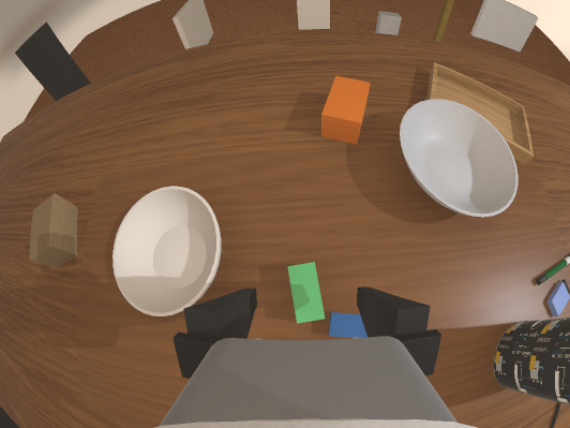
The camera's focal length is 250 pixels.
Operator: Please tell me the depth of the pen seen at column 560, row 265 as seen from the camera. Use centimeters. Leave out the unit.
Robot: 16.7
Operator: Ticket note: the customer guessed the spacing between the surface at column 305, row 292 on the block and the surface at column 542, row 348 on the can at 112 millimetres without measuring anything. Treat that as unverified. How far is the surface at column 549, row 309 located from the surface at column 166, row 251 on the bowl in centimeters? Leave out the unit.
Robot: 43.5
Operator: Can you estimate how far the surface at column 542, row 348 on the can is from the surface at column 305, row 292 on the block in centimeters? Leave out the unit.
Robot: 20.7
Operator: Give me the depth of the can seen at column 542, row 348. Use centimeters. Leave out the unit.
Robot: 10.2
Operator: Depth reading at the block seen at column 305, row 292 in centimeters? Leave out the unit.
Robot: 19
